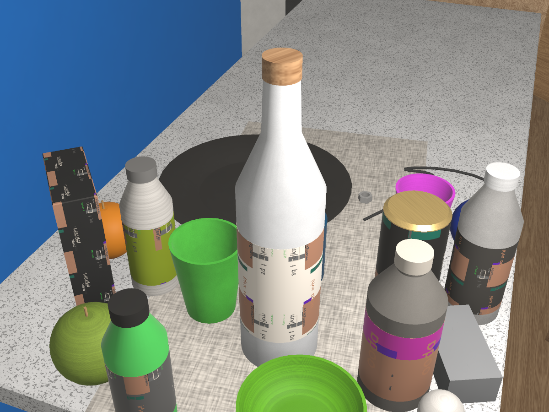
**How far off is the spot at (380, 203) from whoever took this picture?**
840 millimetres.

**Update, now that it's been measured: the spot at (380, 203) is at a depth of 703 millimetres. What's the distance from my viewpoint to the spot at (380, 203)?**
703 millimetres.

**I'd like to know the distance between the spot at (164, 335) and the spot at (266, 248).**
89 millimetres.

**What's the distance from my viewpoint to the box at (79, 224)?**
475 millimetres.

